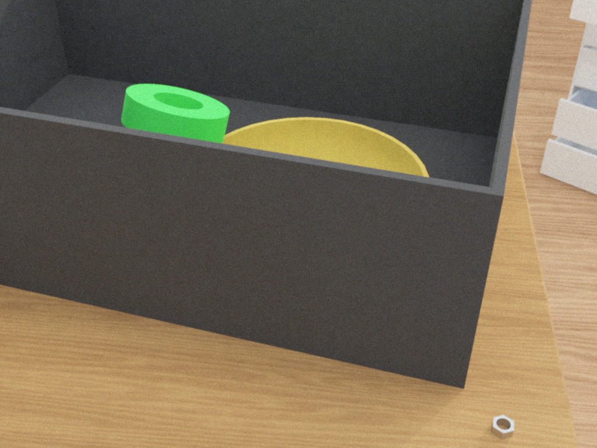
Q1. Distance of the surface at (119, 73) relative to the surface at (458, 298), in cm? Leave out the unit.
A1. 40.8

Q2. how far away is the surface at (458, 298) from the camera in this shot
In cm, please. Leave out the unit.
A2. 35.2

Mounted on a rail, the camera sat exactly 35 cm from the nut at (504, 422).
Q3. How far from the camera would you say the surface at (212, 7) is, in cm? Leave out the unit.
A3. 56

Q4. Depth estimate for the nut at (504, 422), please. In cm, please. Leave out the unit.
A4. 35

